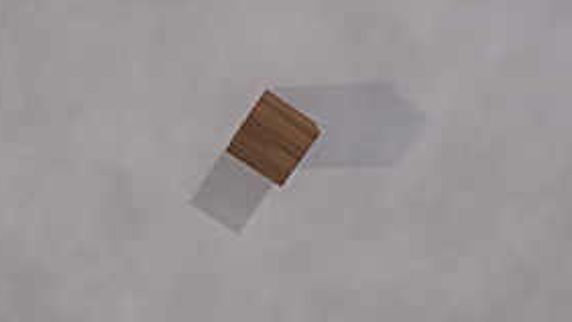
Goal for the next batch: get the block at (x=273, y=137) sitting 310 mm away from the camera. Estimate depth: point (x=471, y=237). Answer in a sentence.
Seen from the camera, point (x=471, y=237) lies at a depth of 353 mm.
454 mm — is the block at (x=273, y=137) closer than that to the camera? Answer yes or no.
Yes
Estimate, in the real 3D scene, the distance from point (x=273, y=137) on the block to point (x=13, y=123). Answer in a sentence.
From point (x=273, y=137) on the block to point (x=13, y=123) it is 218 mm.
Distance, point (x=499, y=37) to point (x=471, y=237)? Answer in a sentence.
The segment joining point (x=499, y=37) and point (x=471, y=237) has a length of 162 mm.
